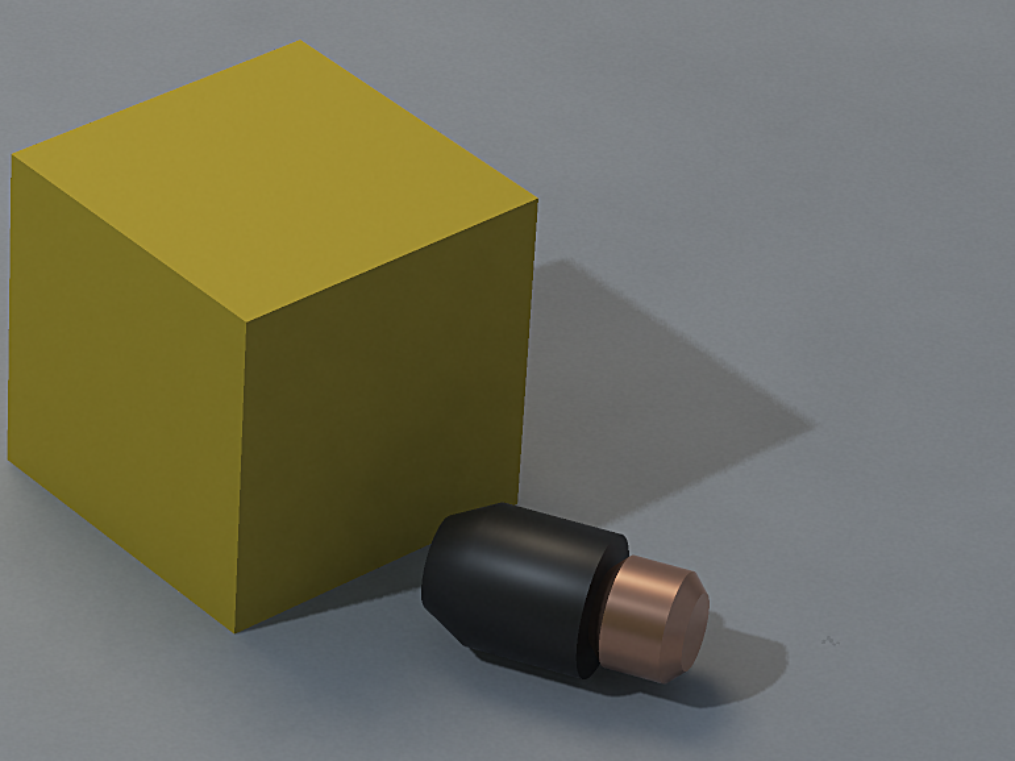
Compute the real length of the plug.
About 1.6 in.
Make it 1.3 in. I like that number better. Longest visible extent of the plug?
About 1.6 in.
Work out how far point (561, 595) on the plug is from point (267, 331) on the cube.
About 2.2 in.
